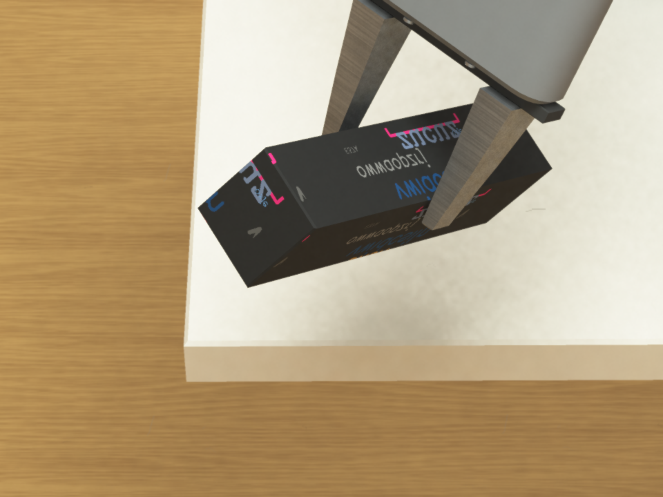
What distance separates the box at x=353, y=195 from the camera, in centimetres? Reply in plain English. The camera is 132 cm from the box at x=353, y=195.
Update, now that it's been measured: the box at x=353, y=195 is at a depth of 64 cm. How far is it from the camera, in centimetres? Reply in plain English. 64 cm from the camera.
